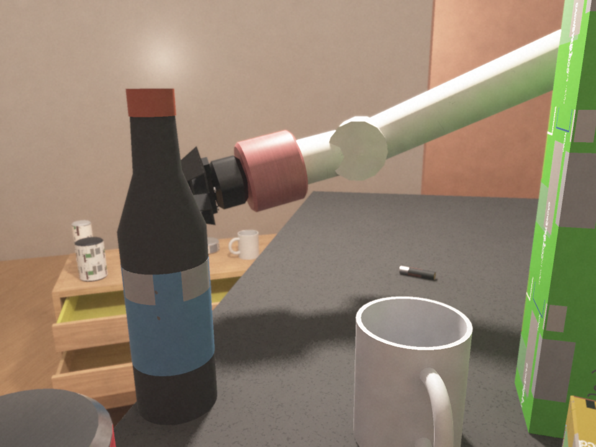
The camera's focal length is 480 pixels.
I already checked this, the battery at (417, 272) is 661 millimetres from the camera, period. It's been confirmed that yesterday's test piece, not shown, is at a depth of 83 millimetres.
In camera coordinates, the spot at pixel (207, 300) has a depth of 377 millimetres.
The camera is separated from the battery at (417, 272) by 661 millimetres.
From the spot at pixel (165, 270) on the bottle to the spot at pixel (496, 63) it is 369 millimetres.
